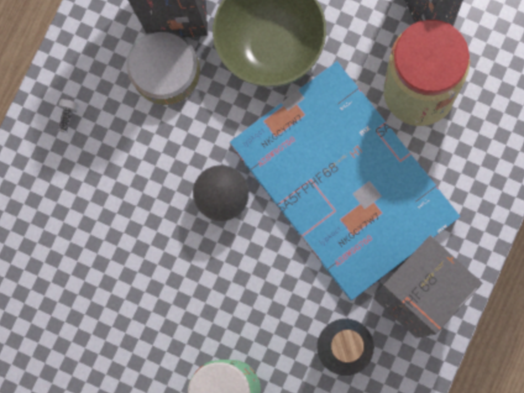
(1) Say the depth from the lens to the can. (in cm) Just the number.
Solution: 106.2
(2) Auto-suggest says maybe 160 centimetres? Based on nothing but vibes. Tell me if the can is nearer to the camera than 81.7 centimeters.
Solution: No
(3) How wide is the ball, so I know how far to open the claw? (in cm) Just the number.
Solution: 6.4
